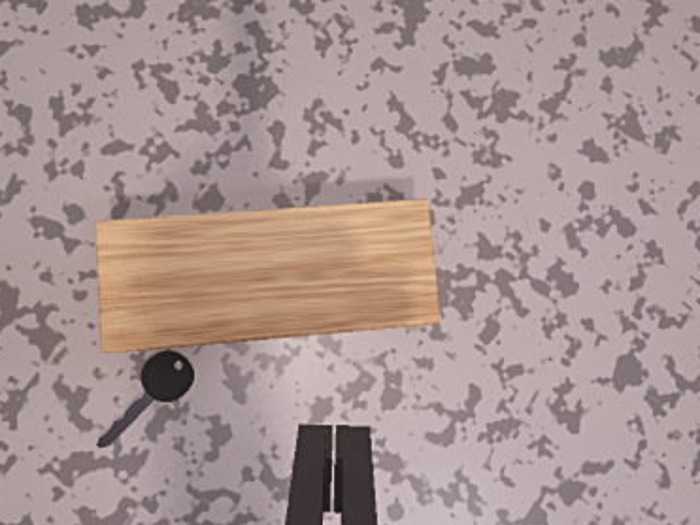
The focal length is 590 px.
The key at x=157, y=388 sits 261 mm from the camera.
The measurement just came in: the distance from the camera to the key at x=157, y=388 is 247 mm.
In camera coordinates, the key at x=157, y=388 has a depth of 247 mm.
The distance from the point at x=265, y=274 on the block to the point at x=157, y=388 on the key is 68 mm.
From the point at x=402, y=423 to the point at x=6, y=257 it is 184 mm.
